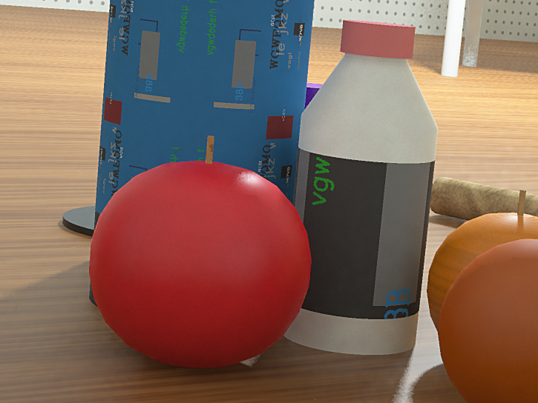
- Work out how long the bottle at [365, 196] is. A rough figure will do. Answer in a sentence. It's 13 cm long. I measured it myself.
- It's 13 cm, as stated.
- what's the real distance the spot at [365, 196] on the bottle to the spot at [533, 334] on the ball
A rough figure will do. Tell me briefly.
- 12 cm
